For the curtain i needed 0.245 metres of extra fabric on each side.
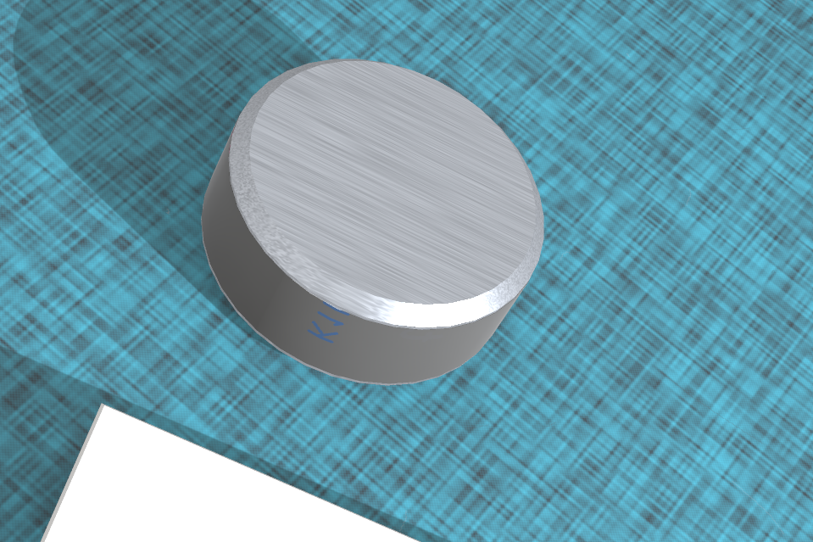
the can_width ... 0.082 metres.
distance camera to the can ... 0.531 metres.
